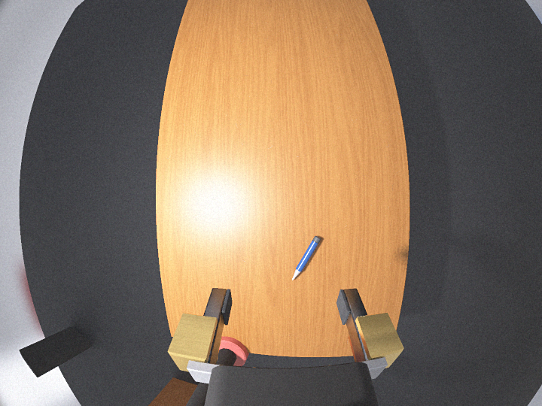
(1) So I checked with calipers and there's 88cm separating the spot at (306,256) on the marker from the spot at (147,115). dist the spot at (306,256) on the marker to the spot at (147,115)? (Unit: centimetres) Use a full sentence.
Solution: From the spot at (306,256) on the marker to the spot at (147,115) it is 88 cm.
